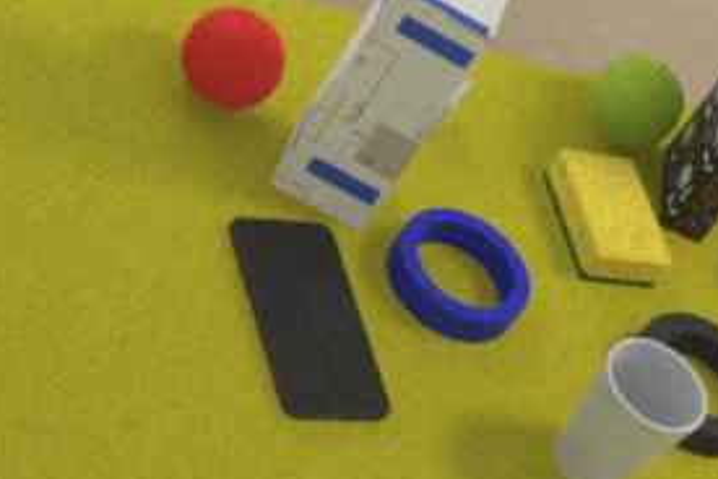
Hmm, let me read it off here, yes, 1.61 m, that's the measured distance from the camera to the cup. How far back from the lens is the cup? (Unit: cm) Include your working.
Distance ≈ 161.0 cm (from the question)
So the depth is 161.0 cm.
